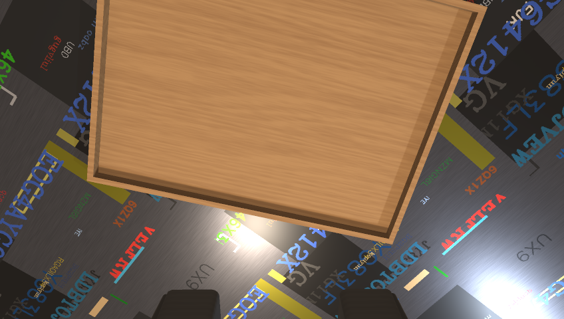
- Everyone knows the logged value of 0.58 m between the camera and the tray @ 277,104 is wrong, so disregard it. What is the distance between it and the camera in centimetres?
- 30.4 cm
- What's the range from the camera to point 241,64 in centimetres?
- 29.3 cm
